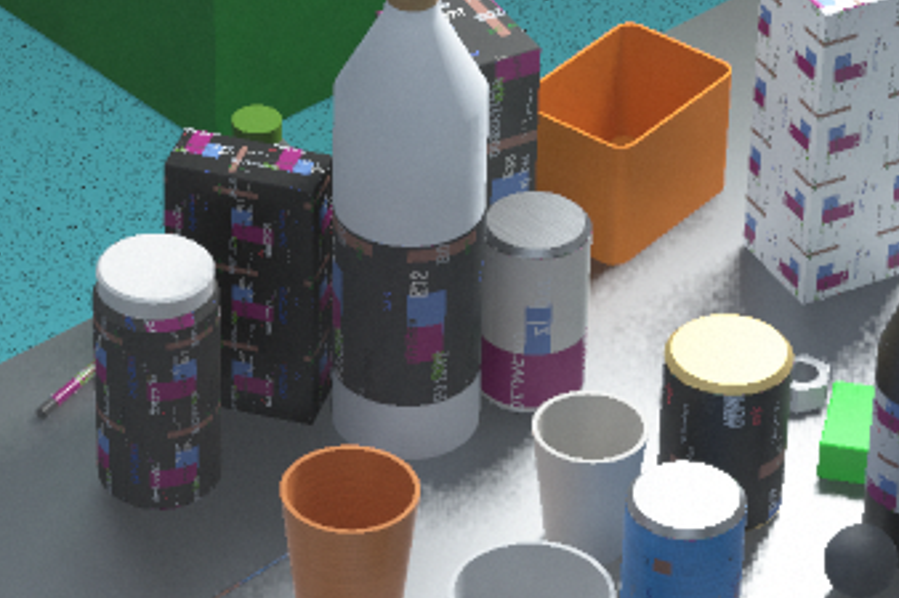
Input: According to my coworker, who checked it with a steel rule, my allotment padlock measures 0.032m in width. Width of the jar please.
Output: It measures about 0.07m.
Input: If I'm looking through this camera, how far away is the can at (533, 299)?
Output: Its depth is about 2.79m.
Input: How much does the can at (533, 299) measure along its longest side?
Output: 0.13m or so.
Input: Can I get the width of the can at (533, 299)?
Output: I'd put it at 0.06m.
